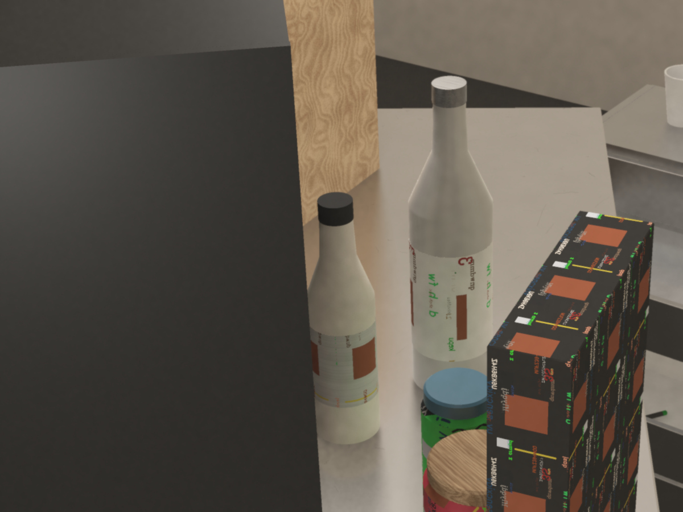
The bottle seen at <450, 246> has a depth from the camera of 50.8 inches.
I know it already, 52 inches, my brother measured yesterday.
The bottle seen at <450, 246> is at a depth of 52 inches.
